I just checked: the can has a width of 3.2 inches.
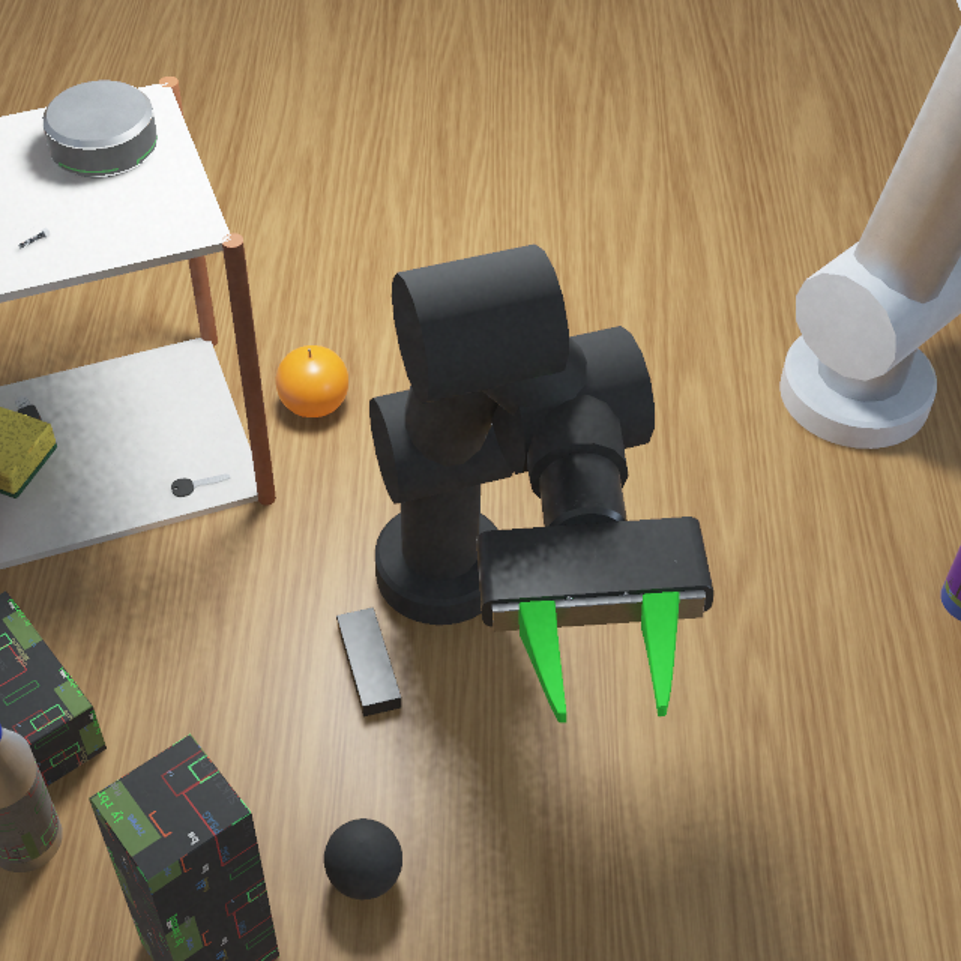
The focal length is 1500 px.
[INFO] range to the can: 44.6 inches
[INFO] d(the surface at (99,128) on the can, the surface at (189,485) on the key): 13.1 inches
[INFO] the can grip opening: 3.2 inches
